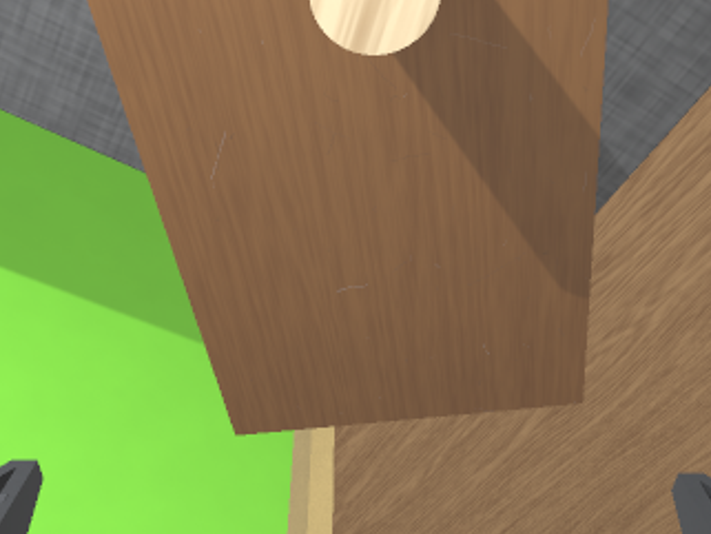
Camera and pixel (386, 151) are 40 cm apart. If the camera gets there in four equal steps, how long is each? 10 cm.
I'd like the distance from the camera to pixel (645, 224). Approximately 136.2 cm.
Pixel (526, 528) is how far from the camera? Approximately 189.8 cm.
